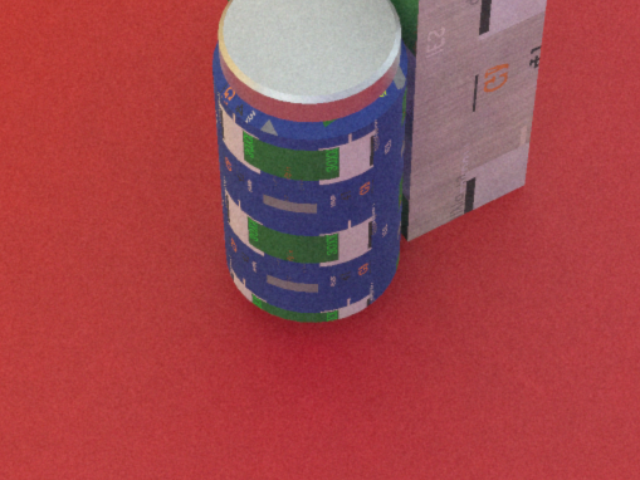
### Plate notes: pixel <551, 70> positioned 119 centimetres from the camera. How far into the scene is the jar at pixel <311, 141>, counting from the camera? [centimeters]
The camera is 96.4 centimetres from the jar at pixel <311, 141>.

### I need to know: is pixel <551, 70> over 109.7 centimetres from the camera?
Yes

